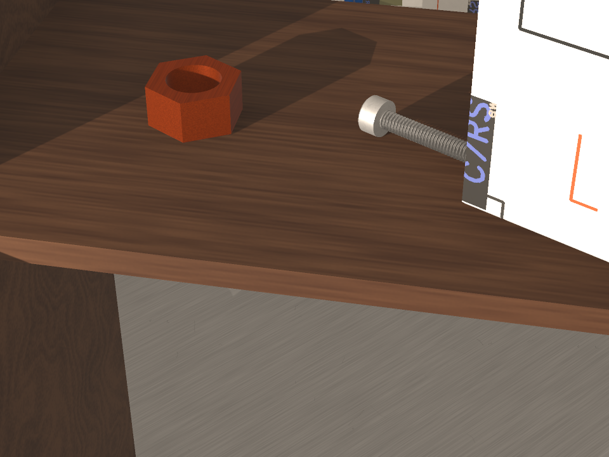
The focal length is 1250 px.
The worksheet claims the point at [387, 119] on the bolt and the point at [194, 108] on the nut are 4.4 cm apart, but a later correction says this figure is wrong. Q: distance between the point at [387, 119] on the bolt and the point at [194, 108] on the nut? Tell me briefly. Straight line: 5.6 cm.
